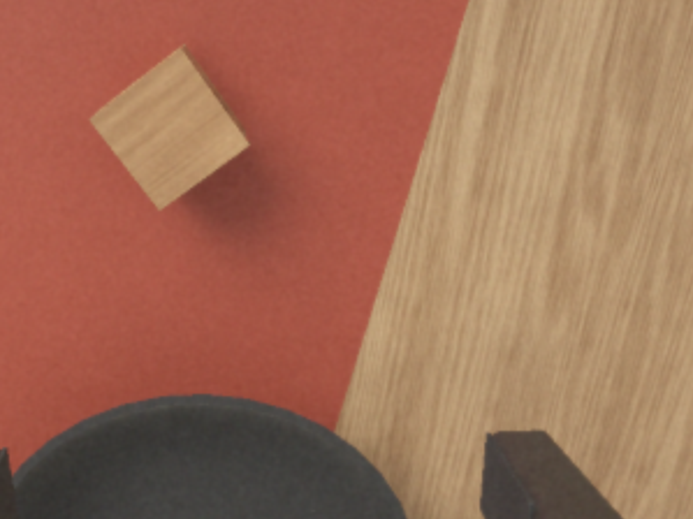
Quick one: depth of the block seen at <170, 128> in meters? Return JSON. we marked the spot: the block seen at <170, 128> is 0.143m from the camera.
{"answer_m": 0.143}
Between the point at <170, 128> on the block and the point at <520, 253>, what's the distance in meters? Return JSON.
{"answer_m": 0.086}
